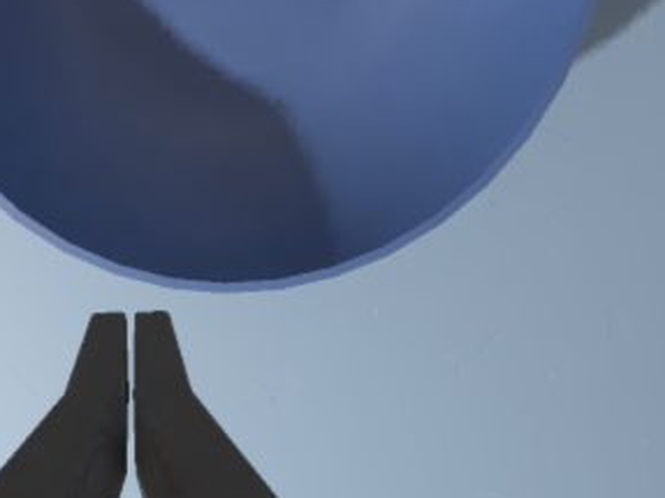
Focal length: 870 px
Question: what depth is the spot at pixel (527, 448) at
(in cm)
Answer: Approximately 31.9 centimeters.

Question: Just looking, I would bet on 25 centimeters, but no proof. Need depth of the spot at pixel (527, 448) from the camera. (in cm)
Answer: Approximately 31.9 centimeters.

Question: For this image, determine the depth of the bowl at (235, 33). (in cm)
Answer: Approximately 25 centimeters.

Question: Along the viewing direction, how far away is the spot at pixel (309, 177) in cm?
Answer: Approximately 25.1 centimeters.

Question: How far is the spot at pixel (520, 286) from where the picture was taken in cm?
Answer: Approximately 29.6 centimeters.

